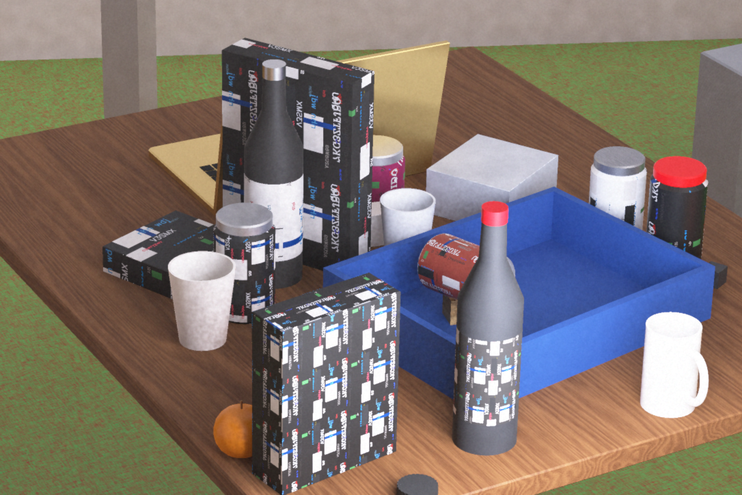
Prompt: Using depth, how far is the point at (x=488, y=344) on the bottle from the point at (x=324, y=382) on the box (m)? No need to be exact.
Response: 0.2

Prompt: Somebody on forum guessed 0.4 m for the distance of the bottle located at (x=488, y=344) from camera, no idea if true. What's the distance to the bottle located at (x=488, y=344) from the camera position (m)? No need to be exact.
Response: 2.8

